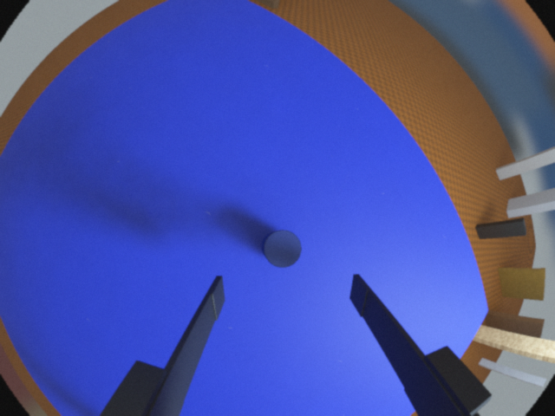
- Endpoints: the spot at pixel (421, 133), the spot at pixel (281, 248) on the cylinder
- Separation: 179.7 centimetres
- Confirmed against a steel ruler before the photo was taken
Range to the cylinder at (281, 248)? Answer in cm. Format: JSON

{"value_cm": 15.9}

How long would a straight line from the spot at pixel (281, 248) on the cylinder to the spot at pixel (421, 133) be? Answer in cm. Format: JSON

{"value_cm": 179.7}

